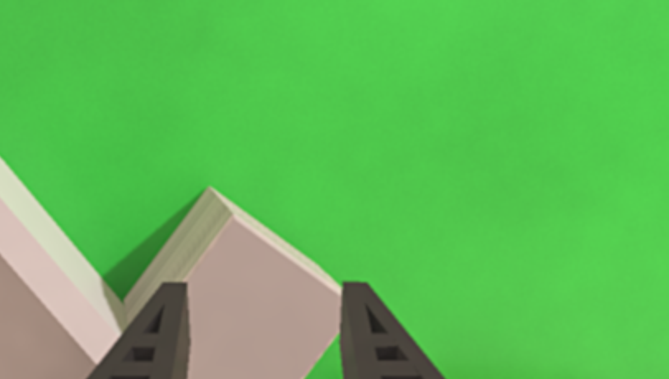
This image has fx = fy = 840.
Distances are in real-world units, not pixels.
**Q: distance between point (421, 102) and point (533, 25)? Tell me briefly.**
Roughly 0.036 m in a straight line.

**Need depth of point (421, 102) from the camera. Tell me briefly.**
Roughly 0.221 m from the viewpoint.

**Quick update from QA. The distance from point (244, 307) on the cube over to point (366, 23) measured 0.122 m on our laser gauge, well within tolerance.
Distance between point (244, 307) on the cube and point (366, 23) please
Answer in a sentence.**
That's given as 0.122 m.

